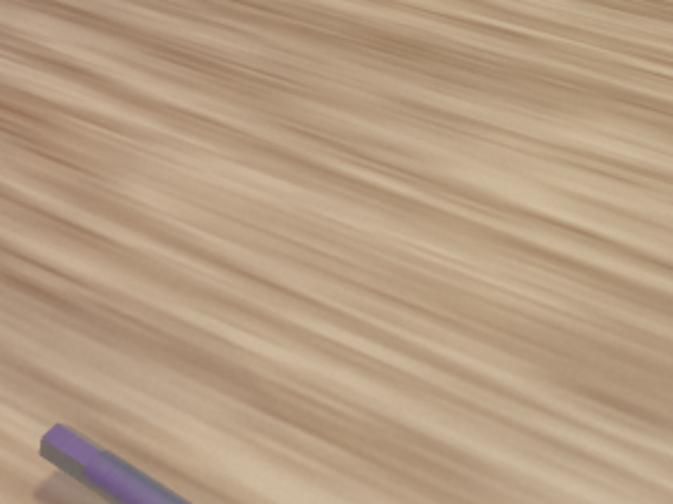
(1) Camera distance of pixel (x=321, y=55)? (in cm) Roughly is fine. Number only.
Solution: 24
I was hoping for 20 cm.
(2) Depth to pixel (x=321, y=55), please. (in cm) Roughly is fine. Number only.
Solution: 24
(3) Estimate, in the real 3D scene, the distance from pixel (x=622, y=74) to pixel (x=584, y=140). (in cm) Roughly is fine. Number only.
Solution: 3
